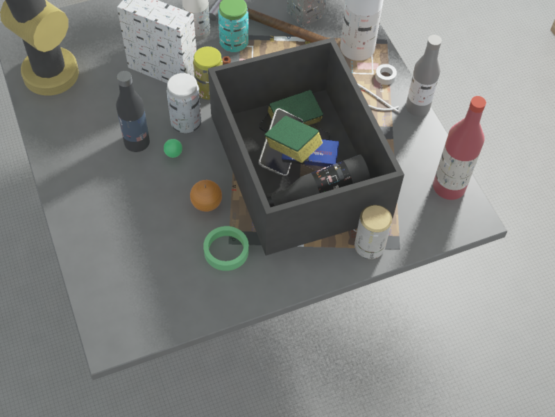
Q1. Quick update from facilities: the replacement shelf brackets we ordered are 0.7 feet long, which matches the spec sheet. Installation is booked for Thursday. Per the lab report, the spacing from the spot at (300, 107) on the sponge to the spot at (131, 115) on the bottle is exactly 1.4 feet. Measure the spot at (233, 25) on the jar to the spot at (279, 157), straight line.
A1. 1.3 feet

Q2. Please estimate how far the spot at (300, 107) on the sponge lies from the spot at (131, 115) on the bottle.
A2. 1.4 feet

